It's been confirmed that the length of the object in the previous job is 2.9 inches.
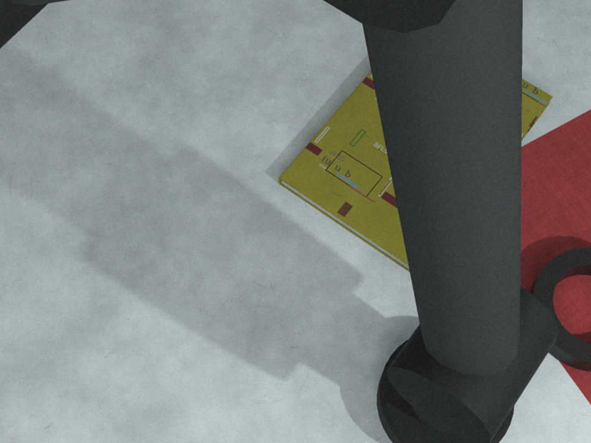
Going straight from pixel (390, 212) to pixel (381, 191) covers 0.9 inches.
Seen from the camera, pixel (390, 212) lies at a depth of 33.9 inches.
